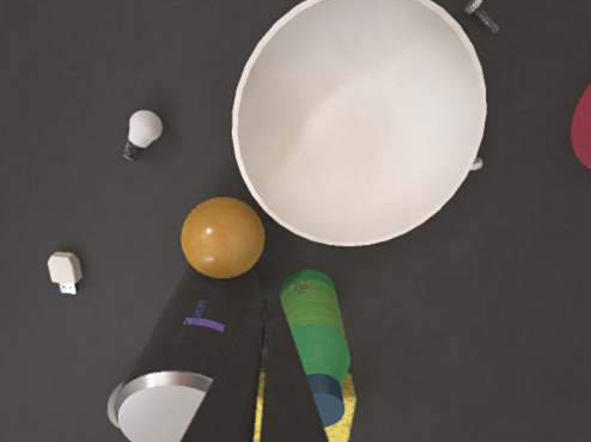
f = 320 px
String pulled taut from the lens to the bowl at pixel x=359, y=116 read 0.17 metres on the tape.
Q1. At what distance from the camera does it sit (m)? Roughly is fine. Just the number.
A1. 0.17

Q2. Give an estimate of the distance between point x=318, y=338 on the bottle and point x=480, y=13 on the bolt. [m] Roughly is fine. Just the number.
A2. 0.17

